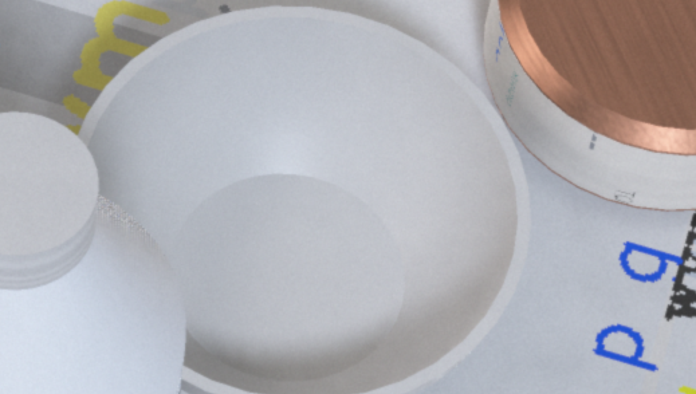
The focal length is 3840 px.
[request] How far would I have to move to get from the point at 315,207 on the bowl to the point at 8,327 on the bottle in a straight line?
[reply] About 8 inches.
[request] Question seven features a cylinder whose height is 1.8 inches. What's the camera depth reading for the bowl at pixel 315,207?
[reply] About 35.4 inches.
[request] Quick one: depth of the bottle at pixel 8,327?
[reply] About 27.8 inches.
